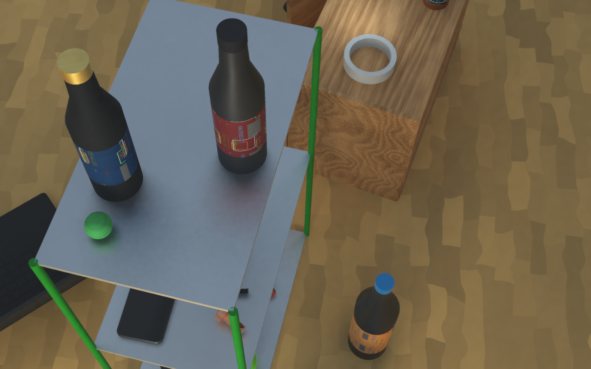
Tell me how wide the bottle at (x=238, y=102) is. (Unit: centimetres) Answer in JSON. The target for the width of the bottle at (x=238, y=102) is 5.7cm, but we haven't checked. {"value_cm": 5.8}
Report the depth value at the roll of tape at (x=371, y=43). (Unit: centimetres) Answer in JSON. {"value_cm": 147.4}
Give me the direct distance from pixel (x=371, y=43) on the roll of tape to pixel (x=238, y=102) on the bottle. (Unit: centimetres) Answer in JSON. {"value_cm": 69.2}
